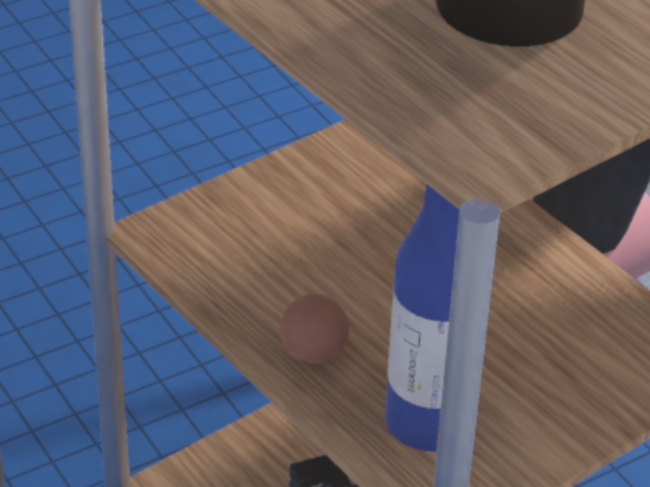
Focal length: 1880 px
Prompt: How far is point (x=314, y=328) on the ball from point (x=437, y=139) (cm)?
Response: About 26.3 cm.

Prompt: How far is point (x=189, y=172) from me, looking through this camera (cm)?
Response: About 188.4 cm.

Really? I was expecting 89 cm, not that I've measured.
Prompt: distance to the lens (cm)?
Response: About 188.4 cm.

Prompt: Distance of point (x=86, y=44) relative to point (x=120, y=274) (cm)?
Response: About 53.4 cm.

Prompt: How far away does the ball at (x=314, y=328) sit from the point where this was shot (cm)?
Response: About 124.3 cm.

